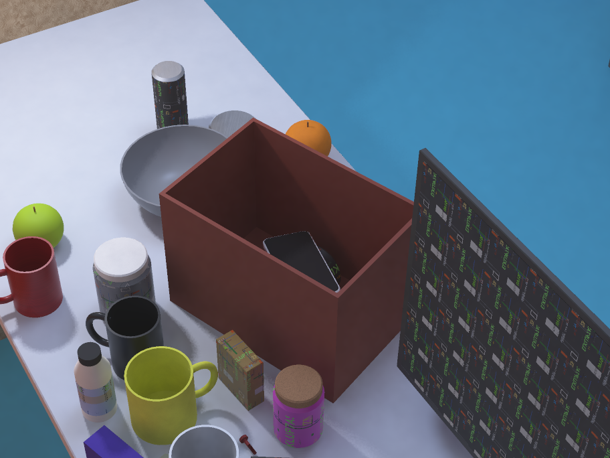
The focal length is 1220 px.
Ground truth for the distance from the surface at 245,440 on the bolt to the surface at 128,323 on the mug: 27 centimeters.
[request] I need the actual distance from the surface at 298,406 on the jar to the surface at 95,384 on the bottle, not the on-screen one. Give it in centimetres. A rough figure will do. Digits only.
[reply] 30
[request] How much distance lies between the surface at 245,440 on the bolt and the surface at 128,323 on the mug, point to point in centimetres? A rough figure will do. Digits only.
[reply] 27
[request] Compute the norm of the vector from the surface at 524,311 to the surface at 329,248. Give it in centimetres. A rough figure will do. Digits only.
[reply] 70
